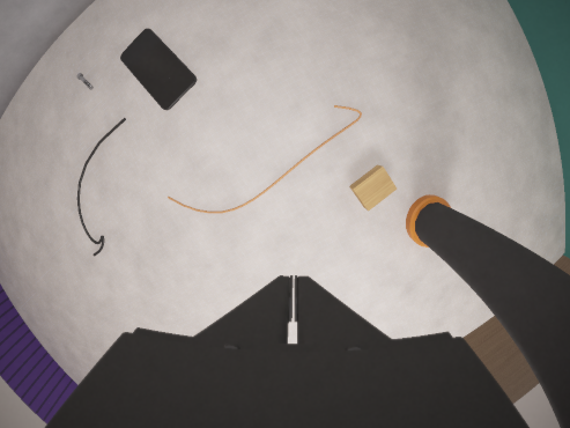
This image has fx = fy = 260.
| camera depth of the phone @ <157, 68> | 33.8 cm. |
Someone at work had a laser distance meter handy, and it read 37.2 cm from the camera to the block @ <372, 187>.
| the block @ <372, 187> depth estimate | 37.2 cm. |
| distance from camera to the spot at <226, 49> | 34 cm. |
